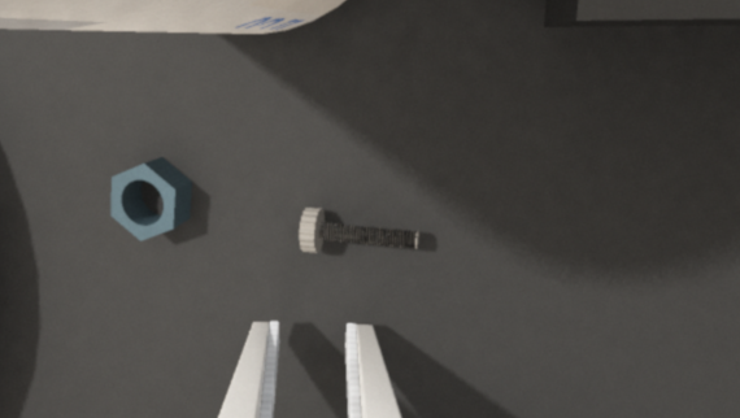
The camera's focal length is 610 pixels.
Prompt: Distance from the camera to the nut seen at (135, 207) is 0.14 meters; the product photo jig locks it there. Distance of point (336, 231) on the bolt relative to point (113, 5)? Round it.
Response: approximately 0.08 meters

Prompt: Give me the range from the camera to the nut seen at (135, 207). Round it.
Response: 0.14 meters

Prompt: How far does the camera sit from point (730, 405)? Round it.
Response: approximately 0.13 meters

